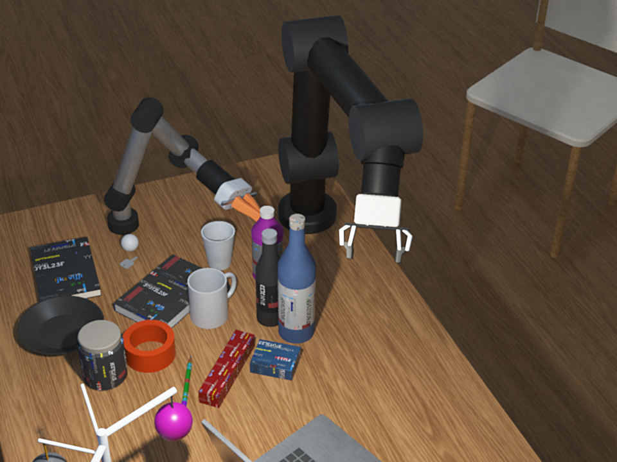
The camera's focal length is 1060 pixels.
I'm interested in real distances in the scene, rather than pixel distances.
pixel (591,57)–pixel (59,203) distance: 2.7 m.
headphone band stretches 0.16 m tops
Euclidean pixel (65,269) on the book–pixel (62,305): 0.11 m.
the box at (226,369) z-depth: 2.1 m.
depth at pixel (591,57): 4.48 m.
